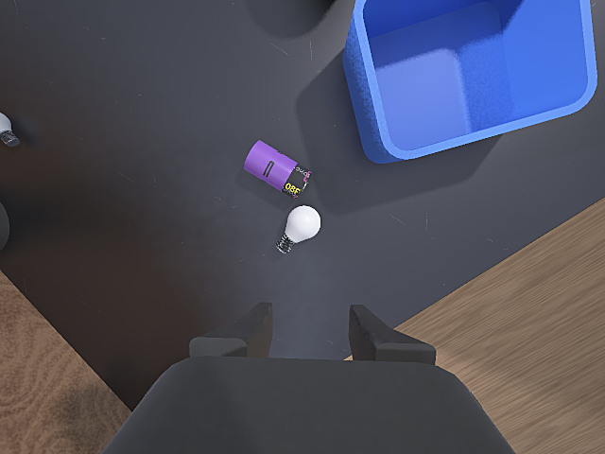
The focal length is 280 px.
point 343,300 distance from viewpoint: 0.33 m
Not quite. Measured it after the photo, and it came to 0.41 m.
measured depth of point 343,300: 0.41 m
